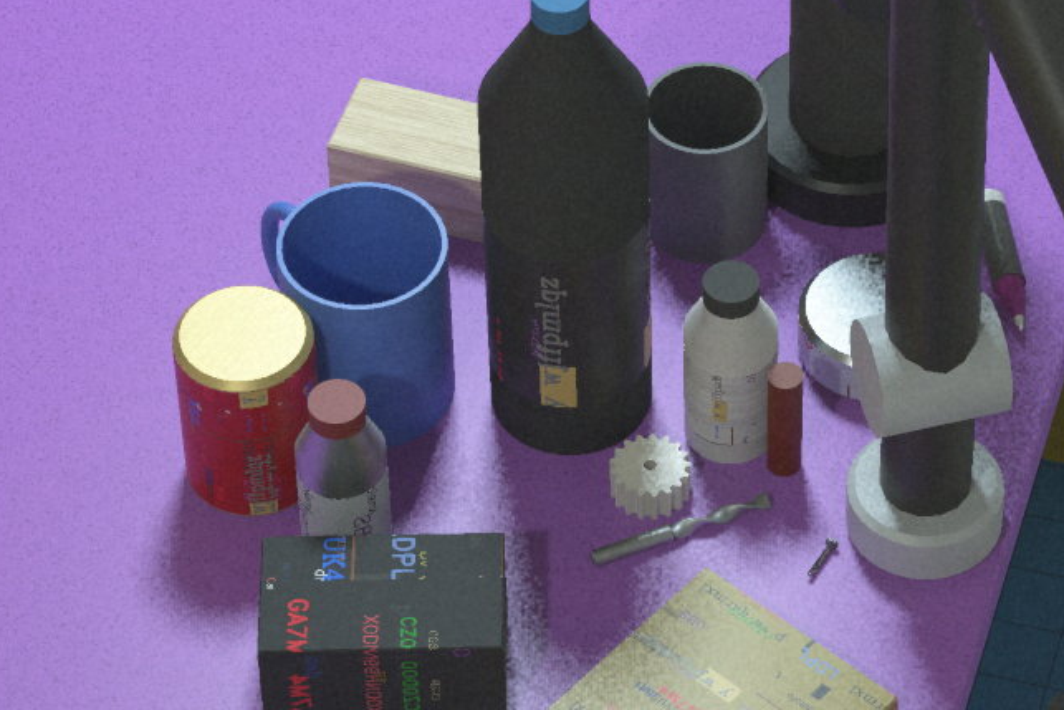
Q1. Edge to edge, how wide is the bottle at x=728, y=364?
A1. roughly 0.05 m

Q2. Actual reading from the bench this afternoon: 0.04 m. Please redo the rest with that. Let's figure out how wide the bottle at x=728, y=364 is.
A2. 0.04 m

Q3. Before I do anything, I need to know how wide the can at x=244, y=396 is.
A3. roughly 0.06 m

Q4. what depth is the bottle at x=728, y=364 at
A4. roughly 2.32 m

